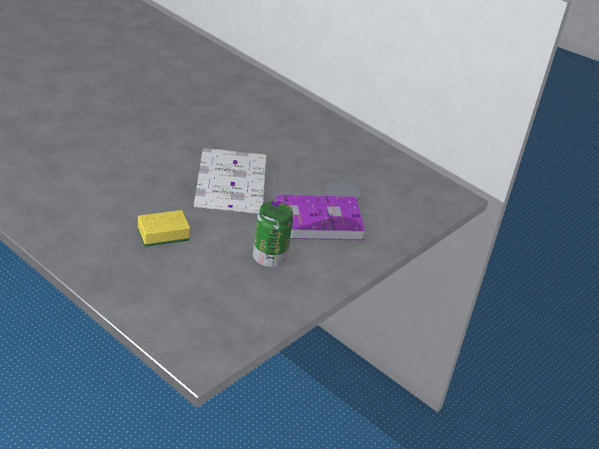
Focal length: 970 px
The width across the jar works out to 0.07 metres.
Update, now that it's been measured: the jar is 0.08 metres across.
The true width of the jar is 0.08 metres.
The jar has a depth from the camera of 2.23 metres.
